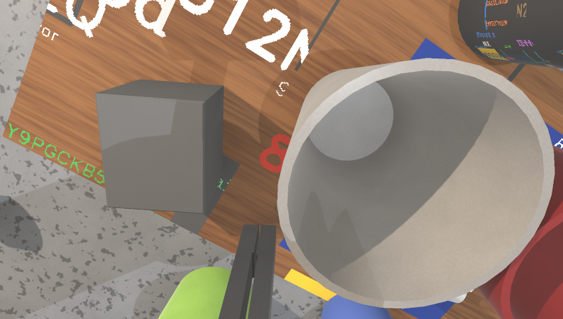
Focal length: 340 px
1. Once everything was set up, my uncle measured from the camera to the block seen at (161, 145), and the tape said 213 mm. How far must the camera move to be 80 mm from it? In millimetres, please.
133 mm
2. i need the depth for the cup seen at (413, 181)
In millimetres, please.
Around 225 mm
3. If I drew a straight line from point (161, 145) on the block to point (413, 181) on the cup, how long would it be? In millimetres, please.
Around 162 mm
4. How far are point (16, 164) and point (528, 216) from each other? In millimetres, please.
Around 362 mm
